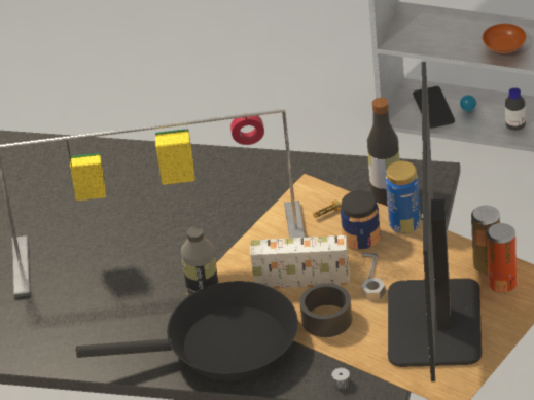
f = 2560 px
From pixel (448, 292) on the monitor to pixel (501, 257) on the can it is 0.14 m.
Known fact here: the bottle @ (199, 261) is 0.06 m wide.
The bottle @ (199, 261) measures 0.06 m across.
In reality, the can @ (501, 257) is 0.05 m wide.
